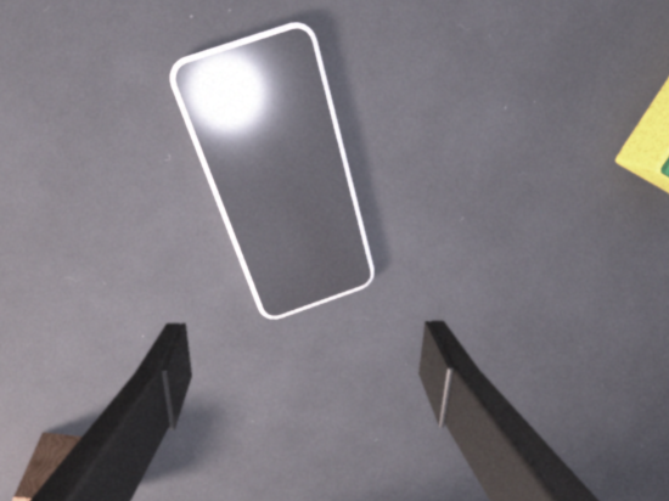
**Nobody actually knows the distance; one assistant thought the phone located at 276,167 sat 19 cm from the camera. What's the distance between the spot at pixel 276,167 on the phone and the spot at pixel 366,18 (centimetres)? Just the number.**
9

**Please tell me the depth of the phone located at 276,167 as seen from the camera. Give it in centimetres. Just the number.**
25.1

